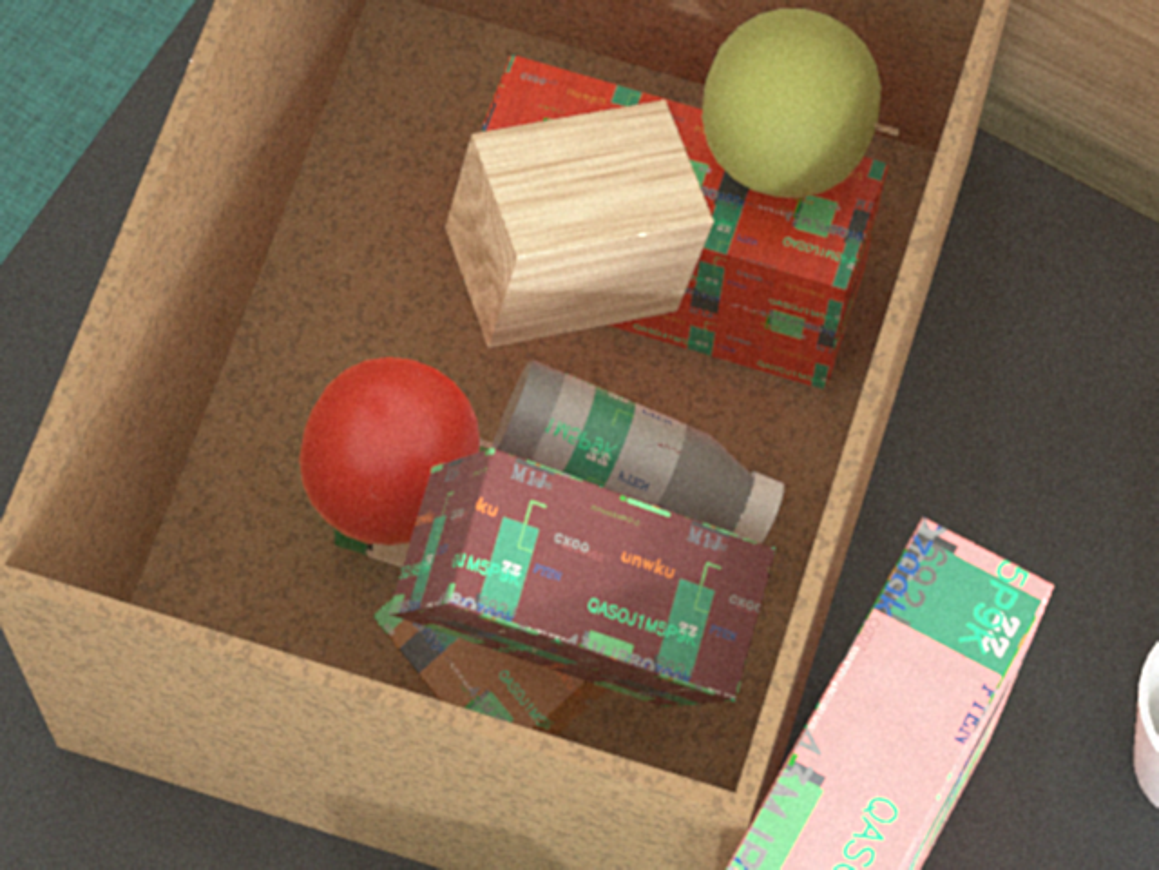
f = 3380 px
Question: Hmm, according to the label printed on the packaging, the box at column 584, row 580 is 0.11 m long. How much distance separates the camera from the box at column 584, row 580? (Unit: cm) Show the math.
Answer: Physical size ≈ 11.0 cm (your figure)
Endpoints: (417, 523), (752, 636)
Apparent size = √((752 − 417)² + (636 − 523)²) = 354 px
Distance = focal length × physical size / apparent size = 3380 × 11.0 / 354 = 105.0 cm
